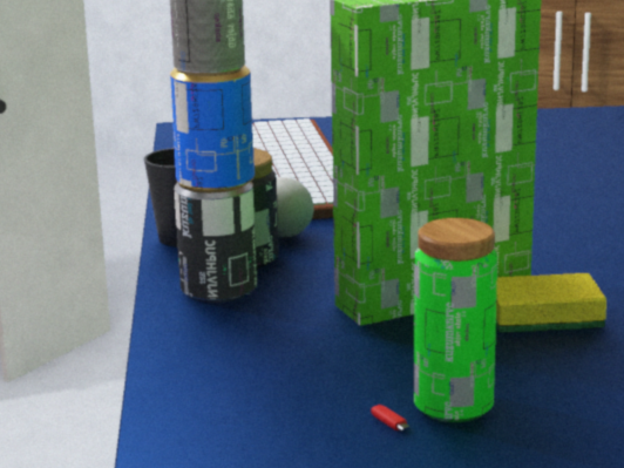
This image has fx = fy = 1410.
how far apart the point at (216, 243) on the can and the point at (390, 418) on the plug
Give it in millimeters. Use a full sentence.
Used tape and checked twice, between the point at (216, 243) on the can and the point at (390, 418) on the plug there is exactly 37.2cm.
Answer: The direct distance between the point at (216, 243) on the can and the point at (390, 418) on the plug works out to 372 mm.
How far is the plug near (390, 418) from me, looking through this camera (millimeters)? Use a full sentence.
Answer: The distance between the lens and the plug near (390, 418) is 1372 mm.
